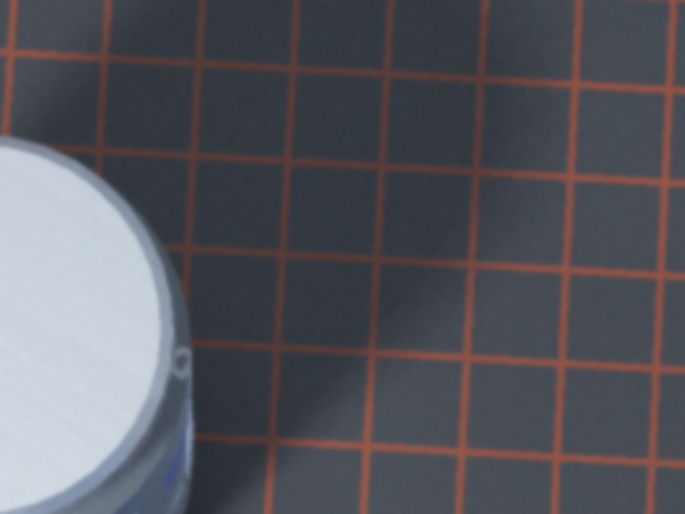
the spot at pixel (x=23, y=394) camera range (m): 1.004
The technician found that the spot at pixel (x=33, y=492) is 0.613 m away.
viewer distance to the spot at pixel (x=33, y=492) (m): 0.613
